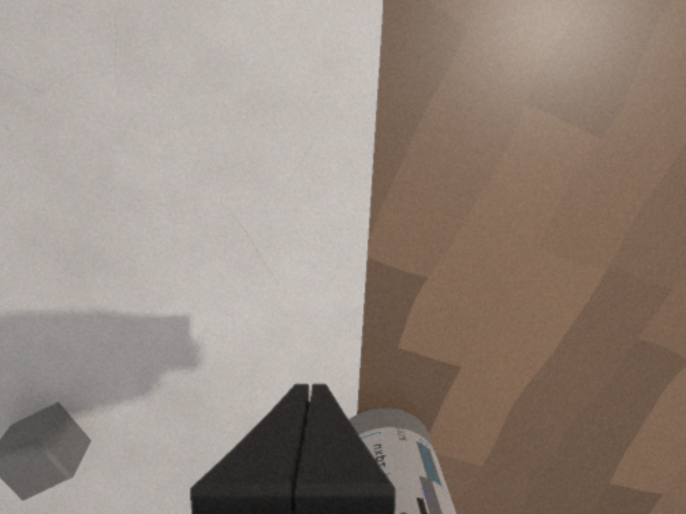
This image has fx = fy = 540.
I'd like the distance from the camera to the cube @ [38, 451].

Roughly 24 centimetres

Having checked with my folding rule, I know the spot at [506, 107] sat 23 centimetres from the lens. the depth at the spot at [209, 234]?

Roughly 24 centimetres

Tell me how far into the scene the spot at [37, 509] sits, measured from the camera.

Roughly 29 centimetres

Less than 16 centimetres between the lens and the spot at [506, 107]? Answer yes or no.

No

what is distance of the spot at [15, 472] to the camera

Roughly 25 centimetres

